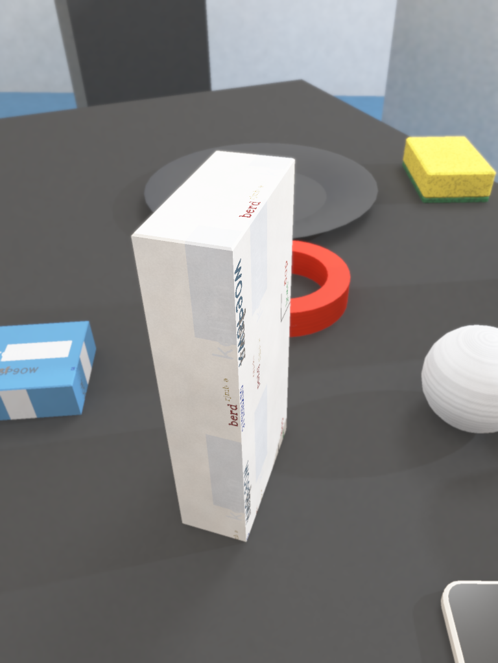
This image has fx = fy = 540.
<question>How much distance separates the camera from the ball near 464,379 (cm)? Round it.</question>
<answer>31 centimetres</answer>
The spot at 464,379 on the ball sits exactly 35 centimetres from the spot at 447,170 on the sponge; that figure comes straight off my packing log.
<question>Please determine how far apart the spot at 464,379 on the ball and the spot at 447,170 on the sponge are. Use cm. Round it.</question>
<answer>35 centimetres</answer>
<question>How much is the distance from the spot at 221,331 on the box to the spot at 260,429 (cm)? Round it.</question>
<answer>9 centimetres</answer>
